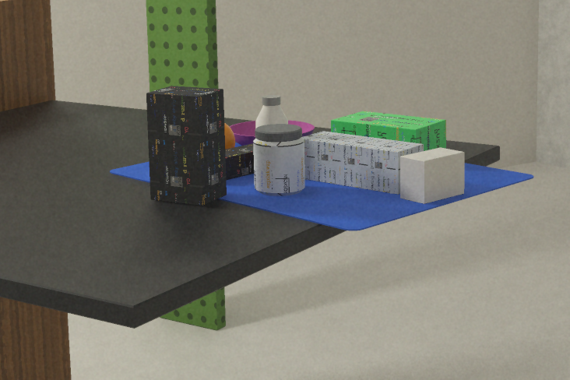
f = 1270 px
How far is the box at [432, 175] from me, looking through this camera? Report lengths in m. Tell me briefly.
About 1.88 m.
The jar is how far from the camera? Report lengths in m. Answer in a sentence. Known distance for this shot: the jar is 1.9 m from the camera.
It's 1.9 m.
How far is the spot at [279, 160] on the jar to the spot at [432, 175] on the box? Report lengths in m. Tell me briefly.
Straight line: 0.23 m.
